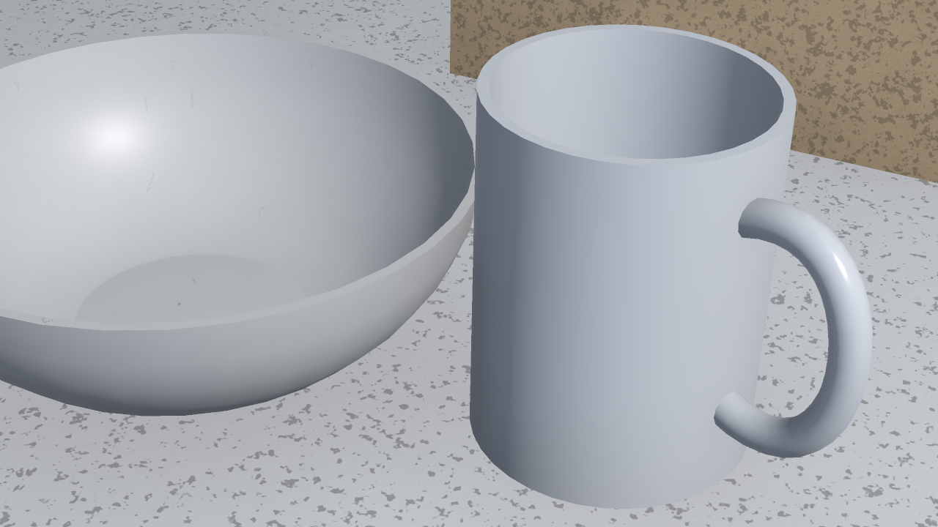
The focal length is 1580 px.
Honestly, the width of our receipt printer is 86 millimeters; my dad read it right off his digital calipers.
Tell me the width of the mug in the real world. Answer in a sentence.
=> Width-wise, the mug comes in at 98 millimeters.
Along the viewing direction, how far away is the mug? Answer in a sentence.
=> The depth of the mug is 367 millimeters.
